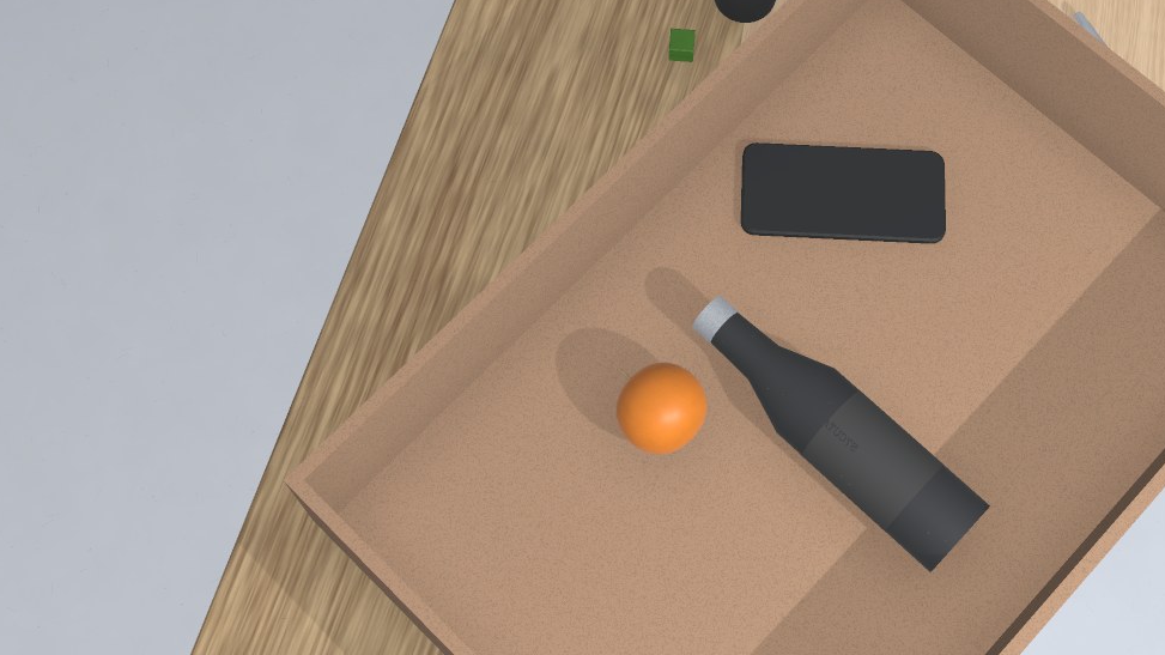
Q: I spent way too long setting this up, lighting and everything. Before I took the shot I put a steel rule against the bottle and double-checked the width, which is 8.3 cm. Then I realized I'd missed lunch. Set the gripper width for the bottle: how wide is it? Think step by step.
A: True size = 8.3 cm (as stated)
No estimate is needed, so the answer is 8.3 cm.
